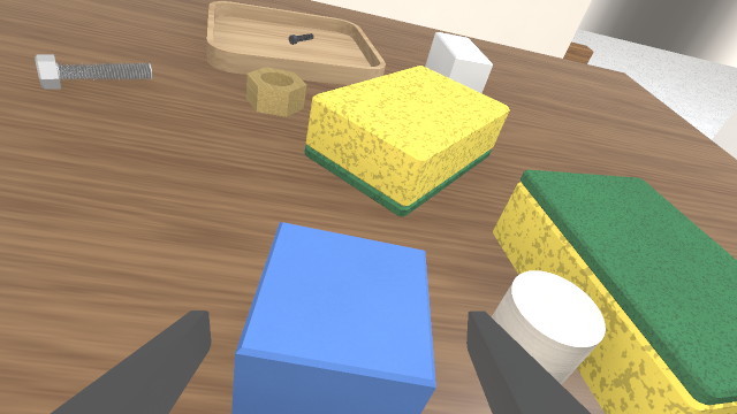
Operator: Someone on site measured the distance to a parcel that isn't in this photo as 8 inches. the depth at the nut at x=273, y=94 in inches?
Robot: 10.3
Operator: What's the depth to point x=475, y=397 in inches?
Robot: 5.8
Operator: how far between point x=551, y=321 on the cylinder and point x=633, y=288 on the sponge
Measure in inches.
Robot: 1.3
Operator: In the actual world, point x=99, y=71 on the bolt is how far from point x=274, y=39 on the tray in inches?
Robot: 6.1
